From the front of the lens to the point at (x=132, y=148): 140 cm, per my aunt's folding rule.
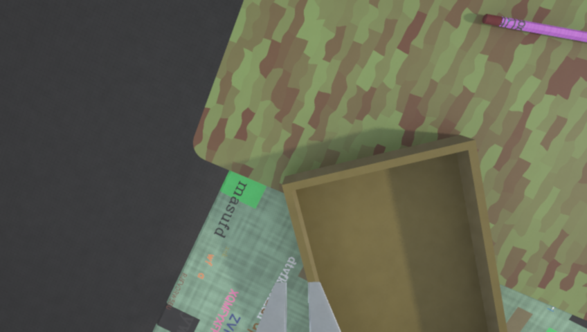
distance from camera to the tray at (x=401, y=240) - 39.3 cm
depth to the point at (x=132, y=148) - 140 cm
